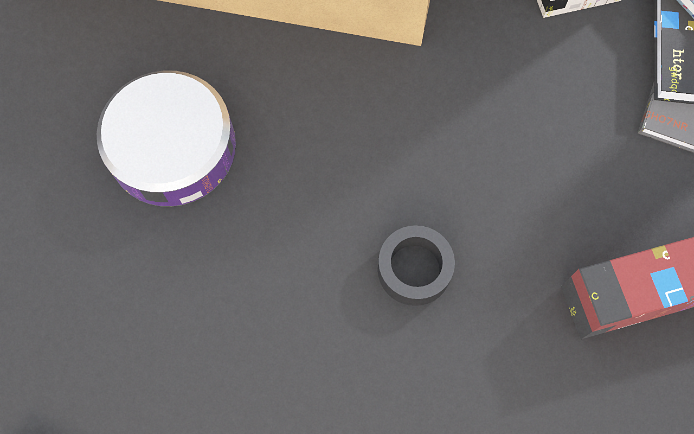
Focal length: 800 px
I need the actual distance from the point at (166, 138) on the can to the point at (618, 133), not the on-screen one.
300 mm

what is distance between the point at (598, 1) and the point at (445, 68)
120 mm

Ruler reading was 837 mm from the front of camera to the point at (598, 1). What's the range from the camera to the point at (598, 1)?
837 mm

